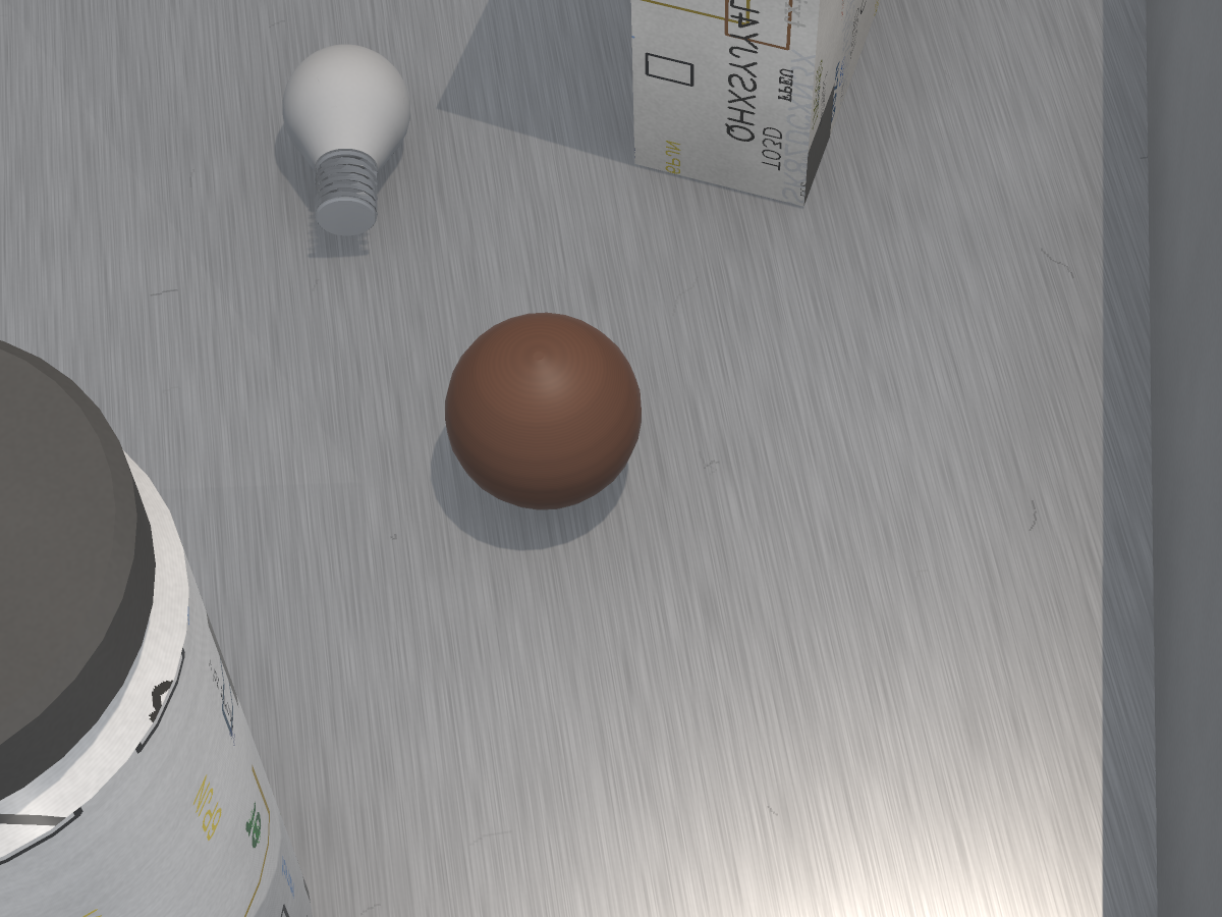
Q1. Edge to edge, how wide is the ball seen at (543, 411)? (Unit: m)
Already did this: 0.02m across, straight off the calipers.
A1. 0.02m

